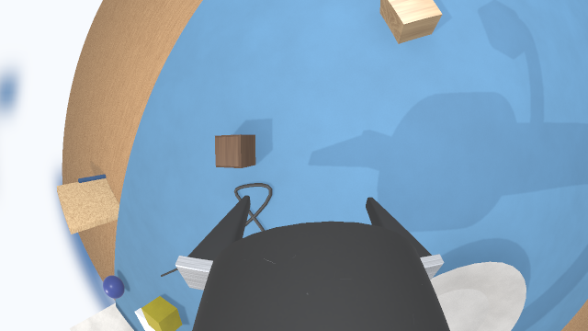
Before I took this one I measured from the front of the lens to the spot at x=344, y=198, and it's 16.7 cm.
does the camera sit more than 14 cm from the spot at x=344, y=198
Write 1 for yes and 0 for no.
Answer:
1
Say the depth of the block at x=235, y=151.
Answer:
About 16.4 cm
